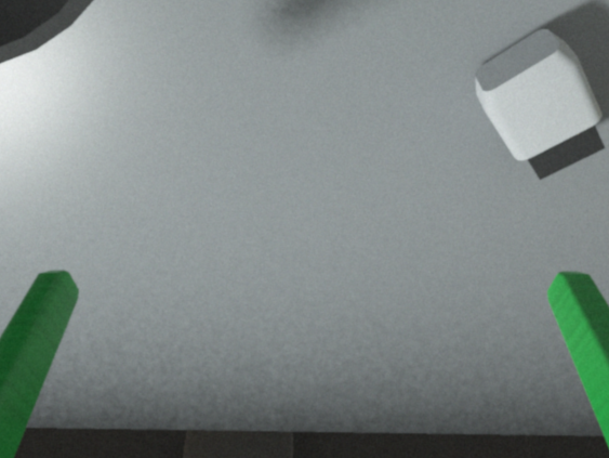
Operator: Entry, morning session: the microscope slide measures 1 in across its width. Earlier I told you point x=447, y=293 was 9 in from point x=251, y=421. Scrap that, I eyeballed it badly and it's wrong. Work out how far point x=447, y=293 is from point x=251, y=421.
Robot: 6.9 in
